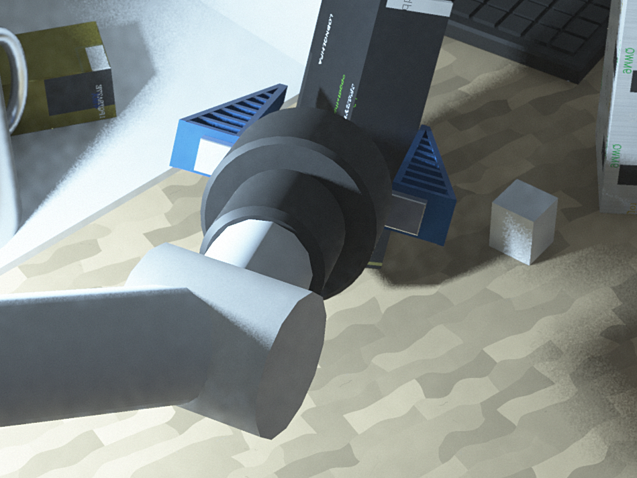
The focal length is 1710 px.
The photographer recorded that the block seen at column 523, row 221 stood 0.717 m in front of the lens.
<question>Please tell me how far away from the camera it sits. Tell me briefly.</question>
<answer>0.717 m from the camera.</answer>
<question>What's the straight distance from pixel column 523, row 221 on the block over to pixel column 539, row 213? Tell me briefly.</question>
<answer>Straight line: 0.008 m.</answer>
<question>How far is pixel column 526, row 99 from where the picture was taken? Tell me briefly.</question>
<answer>0.815 m.</answer>
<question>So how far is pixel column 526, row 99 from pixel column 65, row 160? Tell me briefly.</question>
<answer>0.22 m</answer>
